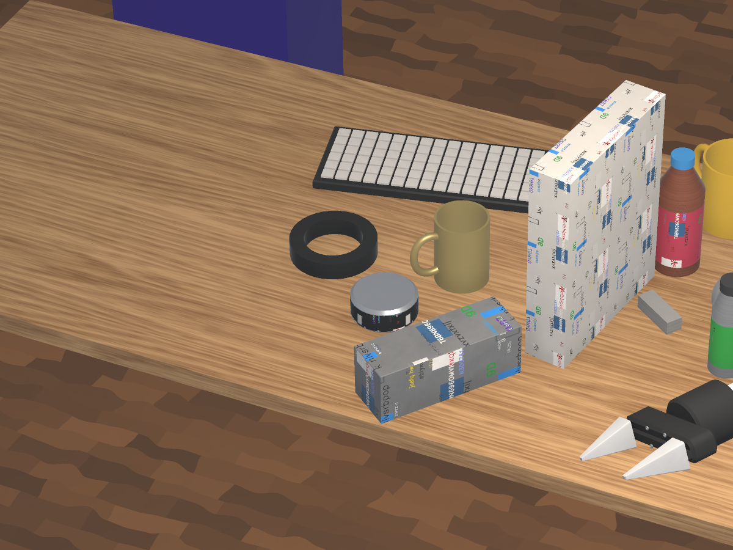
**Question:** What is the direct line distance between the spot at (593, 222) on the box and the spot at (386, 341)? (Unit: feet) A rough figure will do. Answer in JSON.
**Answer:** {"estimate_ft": 1}

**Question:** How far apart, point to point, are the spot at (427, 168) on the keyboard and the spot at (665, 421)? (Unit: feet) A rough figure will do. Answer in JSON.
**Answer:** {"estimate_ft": 2}

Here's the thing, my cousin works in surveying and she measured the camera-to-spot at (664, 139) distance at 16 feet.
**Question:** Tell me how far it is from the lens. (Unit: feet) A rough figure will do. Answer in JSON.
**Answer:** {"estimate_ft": 16}

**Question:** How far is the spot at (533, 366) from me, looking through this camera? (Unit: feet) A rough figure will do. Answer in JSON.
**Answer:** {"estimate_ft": 11}

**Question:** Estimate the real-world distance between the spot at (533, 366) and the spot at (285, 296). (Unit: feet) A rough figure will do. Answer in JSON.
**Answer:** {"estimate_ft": 1}

